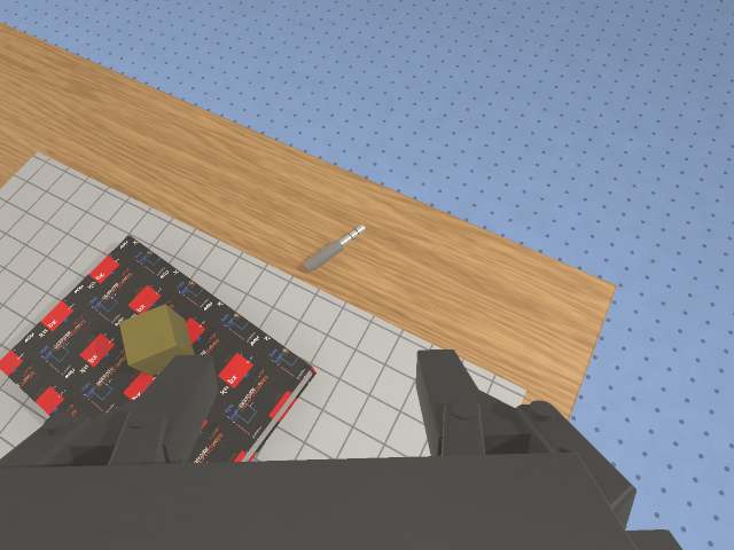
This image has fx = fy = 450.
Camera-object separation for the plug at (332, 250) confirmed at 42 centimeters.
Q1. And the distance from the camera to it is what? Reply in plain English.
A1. No need to estimate: it's 42 centimeters.

